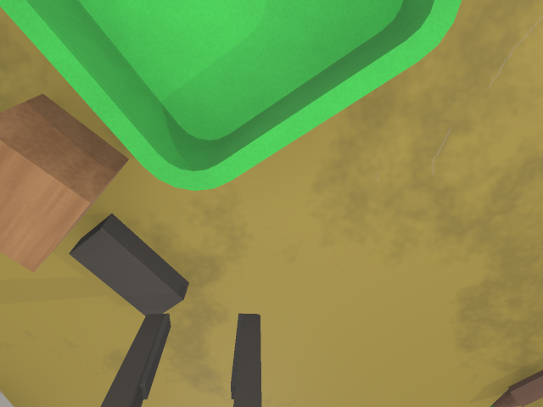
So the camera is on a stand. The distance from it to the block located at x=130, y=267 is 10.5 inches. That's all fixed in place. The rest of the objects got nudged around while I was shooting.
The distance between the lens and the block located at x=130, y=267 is 10.5 inches.
